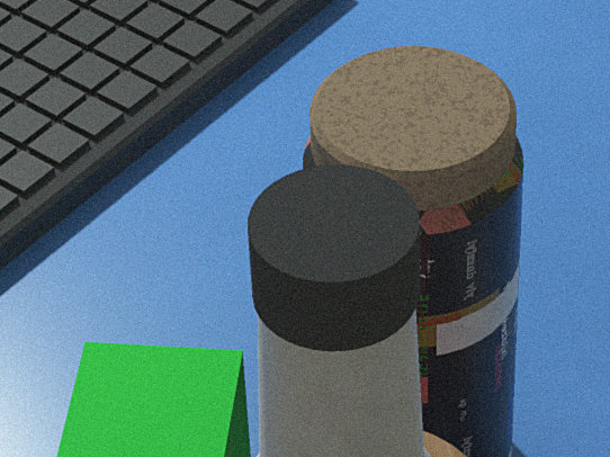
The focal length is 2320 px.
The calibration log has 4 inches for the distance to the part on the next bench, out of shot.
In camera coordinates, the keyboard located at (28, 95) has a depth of 35 inches.
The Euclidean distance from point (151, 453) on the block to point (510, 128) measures 6 inches.
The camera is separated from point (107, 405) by 28 inches.
